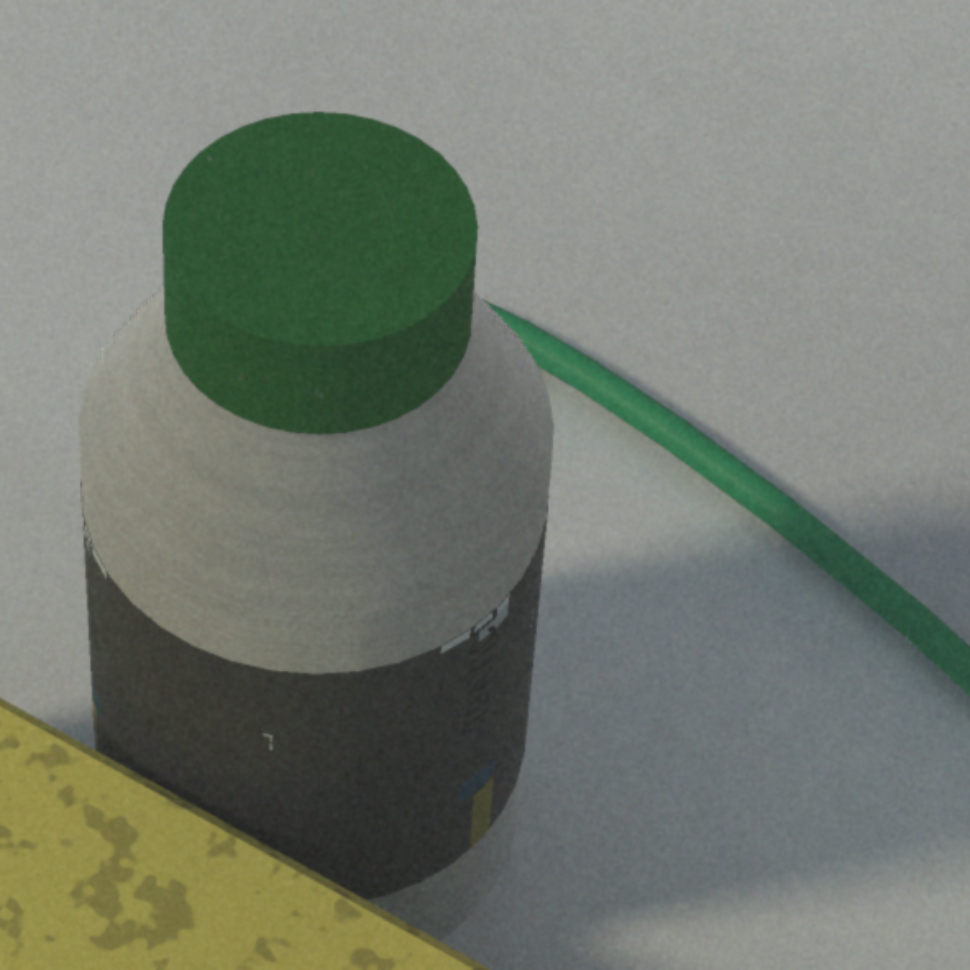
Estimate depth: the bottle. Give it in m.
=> 0.368 meters
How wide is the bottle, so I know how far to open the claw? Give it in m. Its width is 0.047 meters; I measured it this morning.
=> 0.047 meters
